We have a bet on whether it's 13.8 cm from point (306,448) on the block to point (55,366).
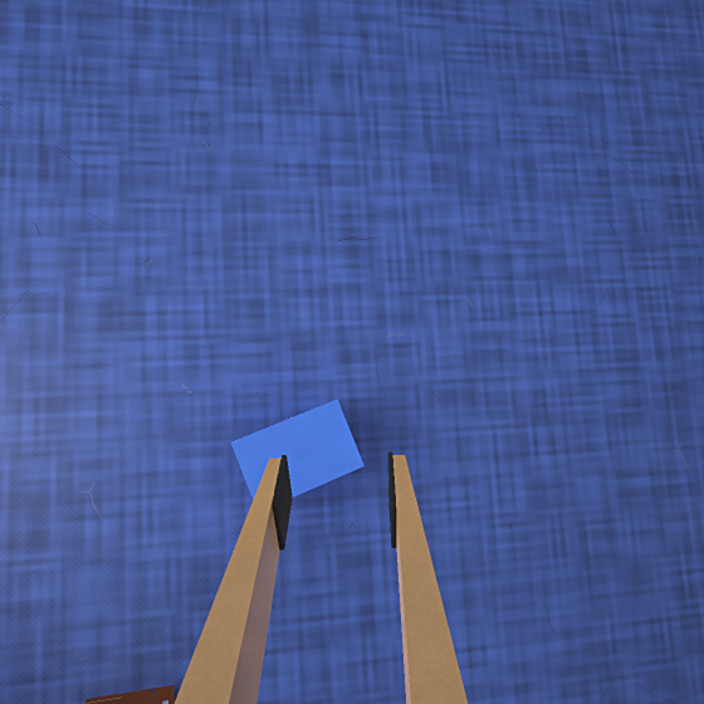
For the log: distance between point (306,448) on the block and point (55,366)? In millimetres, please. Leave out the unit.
135
